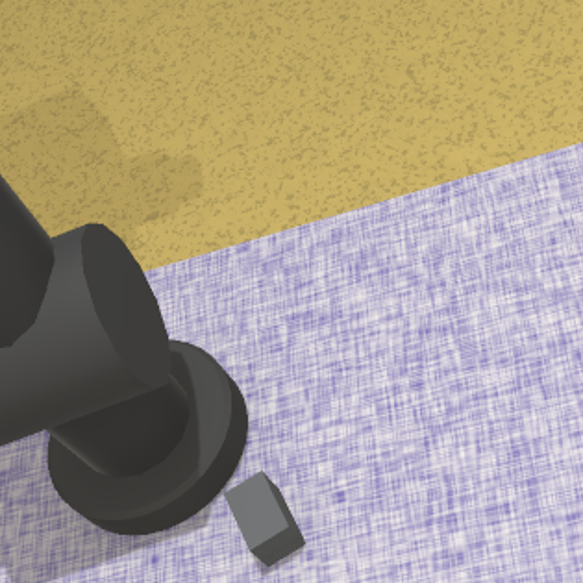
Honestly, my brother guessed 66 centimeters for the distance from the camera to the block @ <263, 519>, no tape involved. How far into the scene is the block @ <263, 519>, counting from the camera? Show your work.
Actual size ≈ 5.6 cm
Endpoints: (245, 481), (282, 555)
Size in pixels = √((282 − 245)² + (555 − 481)²) = 83 px
Focal length ≈ 1200 px
Depth = focal length × actual size / size in pixels = 1200 × 5.6 / 83 = 81.0 cm
